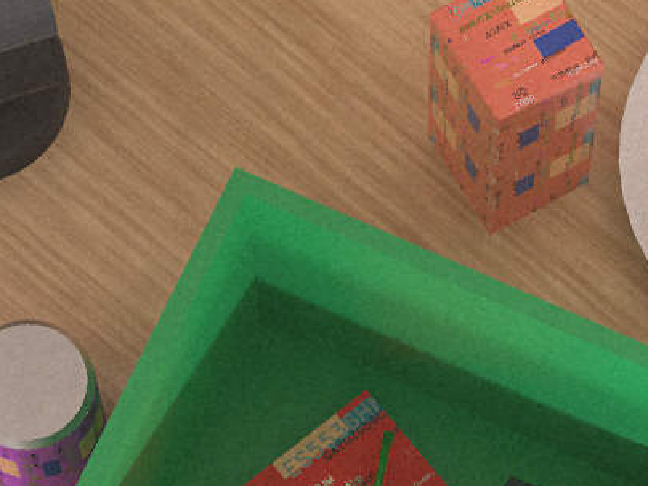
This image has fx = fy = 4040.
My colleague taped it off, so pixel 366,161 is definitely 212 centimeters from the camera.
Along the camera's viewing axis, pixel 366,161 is 212 centimeters out.
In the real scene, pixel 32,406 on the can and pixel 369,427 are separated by 19 centimeters, point to point.
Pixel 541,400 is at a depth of 200 centimeters.
